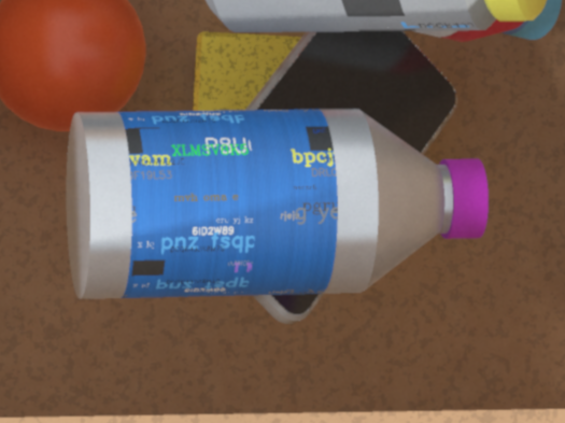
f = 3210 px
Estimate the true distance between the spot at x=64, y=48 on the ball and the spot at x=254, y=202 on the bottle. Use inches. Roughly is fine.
6
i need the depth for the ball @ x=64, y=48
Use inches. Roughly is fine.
51
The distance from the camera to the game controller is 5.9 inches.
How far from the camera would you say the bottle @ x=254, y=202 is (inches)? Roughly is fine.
46
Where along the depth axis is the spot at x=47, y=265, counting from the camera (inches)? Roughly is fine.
53
